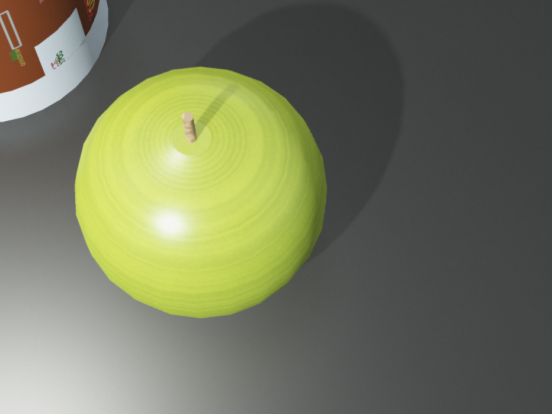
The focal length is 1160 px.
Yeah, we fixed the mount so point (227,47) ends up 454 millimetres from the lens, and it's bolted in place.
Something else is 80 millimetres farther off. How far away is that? 534 millimetres
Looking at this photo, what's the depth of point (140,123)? 357 millimetres
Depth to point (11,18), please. 390 millimetres
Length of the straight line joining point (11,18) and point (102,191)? 76 millimetres
